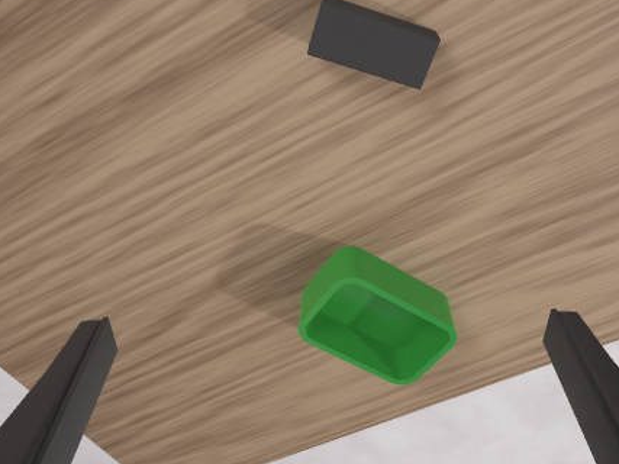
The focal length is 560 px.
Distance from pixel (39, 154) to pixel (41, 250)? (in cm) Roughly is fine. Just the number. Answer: 8
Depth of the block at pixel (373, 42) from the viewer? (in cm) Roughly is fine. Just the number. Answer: 29
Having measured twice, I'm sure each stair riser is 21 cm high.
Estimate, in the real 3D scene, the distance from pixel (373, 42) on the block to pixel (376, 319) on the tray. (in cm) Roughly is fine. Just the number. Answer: 21
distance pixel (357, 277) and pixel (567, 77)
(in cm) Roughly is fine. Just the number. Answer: 18
